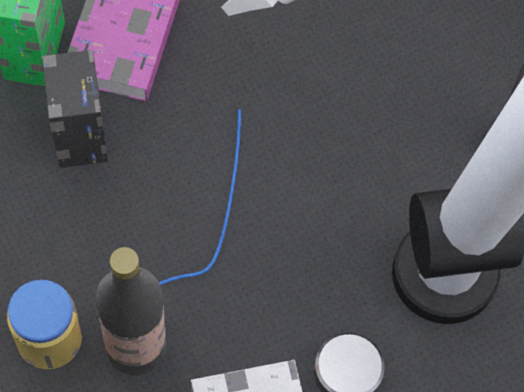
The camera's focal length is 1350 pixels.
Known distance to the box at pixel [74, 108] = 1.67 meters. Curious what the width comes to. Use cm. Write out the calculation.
Distance from the camera: about 167.0 cm (from the question)
Edge pixels: (48, 112), (100, 105)
Apparent size = sqrt((100 - 48)^2 + (112 - 105)^2) = 52 px
True size = distance from the camera * apparent size / focal length = 167.0 * 52 / 1350 = 6.4 cm
